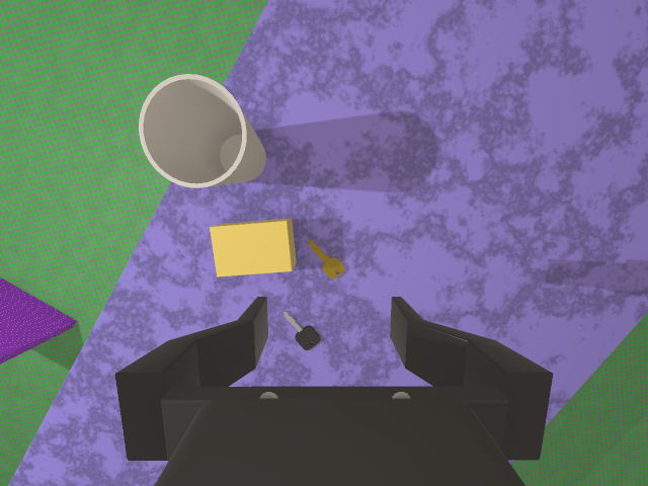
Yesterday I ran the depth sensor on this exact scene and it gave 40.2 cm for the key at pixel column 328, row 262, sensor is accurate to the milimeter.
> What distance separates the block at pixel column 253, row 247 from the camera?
35.4 cm
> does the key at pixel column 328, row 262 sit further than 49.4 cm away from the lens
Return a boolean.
False
